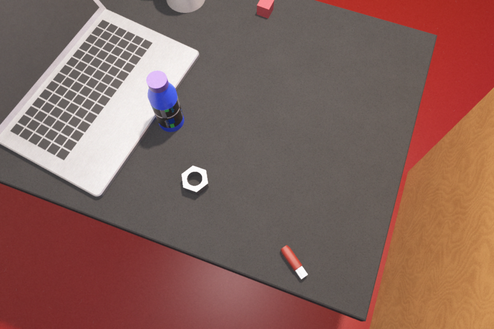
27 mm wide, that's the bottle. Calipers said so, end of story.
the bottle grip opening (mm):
27
